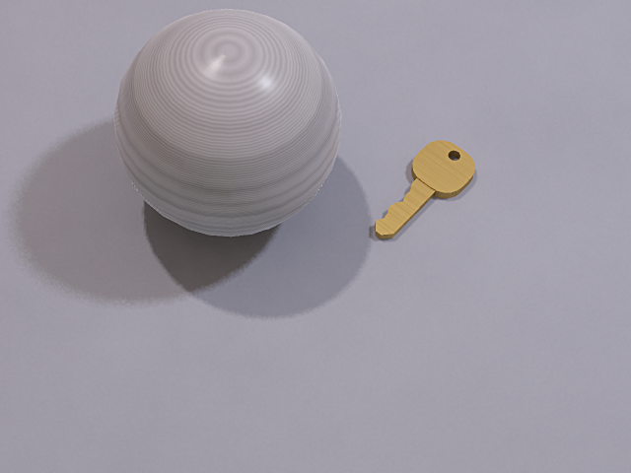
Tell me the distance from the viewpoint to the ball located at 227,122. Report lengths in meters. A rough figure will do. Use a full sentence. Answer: The scene depth at the ball located at 227,122 is 0.35 m.
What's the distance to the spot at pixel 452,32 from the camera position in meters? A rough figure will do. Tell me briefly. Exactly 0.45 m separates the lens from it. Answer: The depth of the spot at pixel 452,32 is 0.45 m.
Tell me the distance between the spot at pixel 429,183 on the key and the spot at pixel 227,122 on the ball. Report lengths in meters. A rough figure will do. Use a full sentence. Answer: Between the spot at pixel 429,183 on the key and the spot at pixel 227,122 on the ball, the distance is 0.09 m.
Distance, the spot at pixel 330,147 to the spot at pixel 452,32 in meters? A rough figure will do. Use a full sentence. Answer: The spot at pixel 330,147 and the spot at pixel 452,32 are 0.1 m apart.
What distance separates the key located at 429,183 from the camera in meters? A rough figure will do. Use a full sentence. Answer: The distance between the lens and the key located at 429,183 is 0.41 m.
